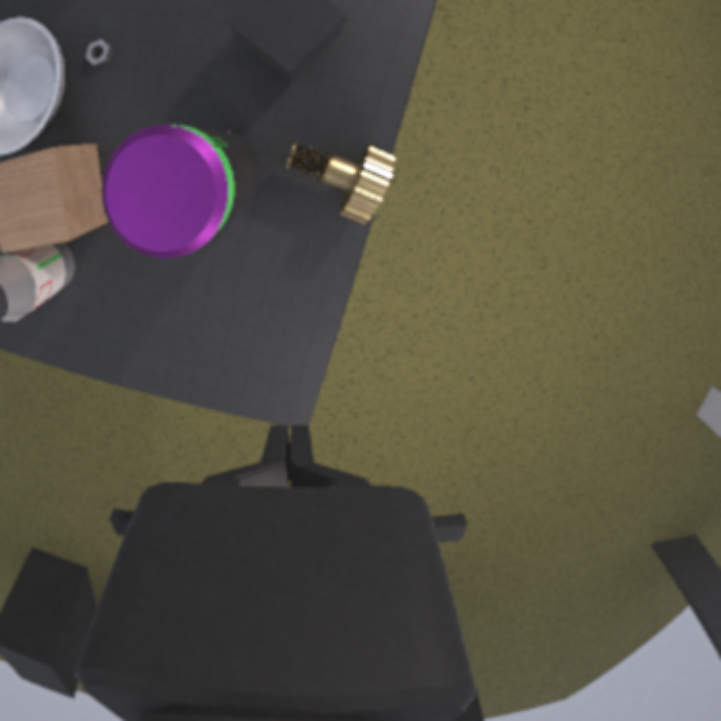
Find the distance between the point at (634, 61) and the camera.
It's roughly 0.789 m from the lens.

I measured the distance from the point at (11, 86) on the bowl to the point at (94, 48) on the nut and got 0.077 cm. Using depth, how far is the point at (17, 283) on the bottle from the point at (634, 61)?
Straight line: 1.342 m.

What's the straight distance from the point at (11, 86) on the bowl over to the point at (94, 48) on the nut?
0.077 cm can't be right. It looks like about 0.077 m.

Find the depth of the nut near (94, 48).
It's 0.193 m away.

